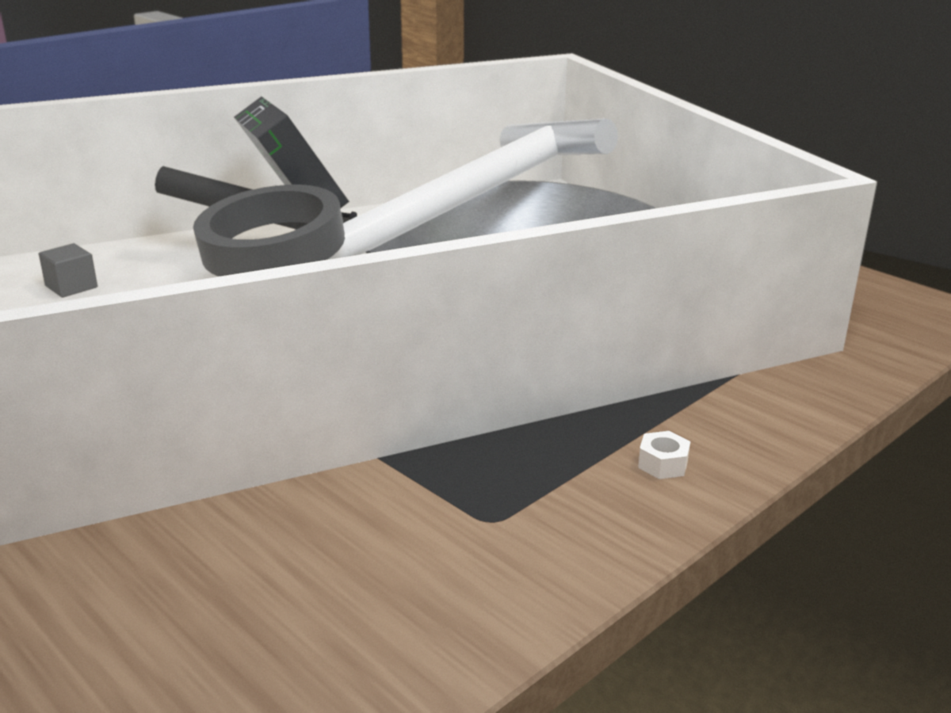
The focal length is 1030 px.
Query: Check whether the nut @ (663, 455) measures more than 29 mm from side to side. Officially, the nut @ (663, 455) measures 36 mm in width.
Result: Yes.
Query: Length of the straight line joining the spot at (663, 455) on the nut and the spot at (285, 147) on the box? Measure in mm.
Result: 488 mm.
